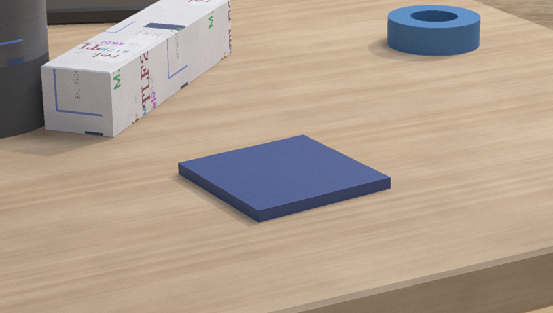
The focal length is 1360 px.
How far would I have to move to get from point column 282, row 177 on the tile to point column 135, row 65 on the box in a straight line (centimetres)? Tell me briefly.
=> About 13.6 centimeters, straight-line.
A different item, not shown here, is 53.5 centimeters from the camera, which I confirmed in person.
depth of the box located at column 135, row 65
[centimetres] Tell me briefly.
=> 75.7 centimeters, roughly.
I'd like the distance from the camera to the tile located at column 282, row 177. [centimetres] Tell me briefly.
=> About 66.7 centimeters from the camera.
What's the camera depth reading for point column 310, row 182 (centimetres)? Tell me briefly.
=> Close to 66 centimeters.
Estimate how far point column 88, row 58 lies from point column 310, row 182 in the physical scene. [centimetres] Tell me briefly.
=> Somewhere around 16.6 centimeters.
